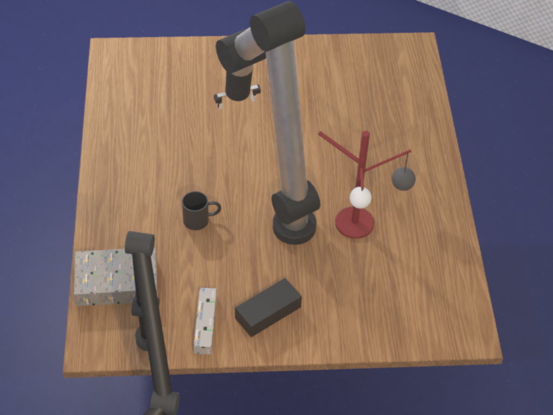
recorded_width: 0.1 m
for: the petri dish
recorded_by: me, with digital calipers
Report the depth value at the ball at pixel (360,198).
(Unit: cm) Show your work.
True span: about 5.5 cm
Endpoints: (353, 190), (368, 205)
Apparent span = sqrt((368 - 353)^2 + (205 - 190)^2) = 21 px
Focal length: about 1100 px
Depth = focal length * true span / apparent span = 1100 * 5.5 / 21 = 288.1 cm
